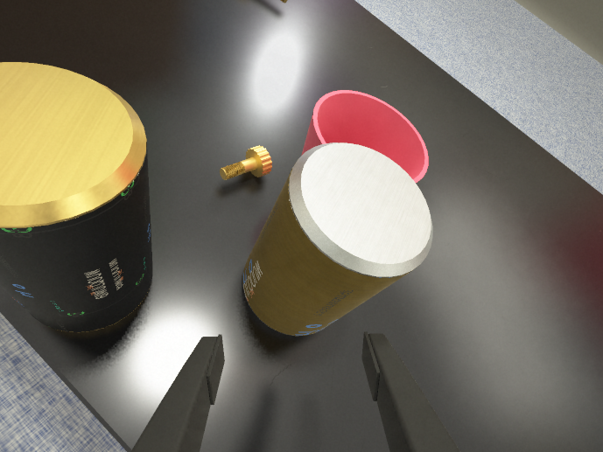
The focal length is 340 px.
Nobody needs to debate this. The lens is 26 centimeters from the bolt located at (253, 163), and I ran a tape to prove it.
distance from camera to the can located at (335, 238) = 13.2 centimeters
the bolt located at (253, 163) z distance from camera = 26 centimeters
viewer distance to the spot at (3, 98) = 10.1 centimeters
